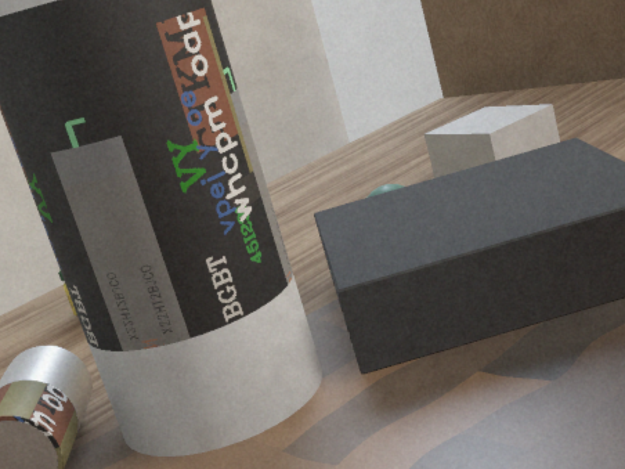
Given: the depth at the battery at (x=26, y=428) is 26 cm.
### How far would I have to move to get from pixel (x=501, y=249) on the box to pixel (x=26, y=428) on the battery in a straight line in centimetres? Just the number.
13.7

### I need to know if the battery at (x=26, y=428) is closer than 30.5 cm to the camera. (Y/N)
Y

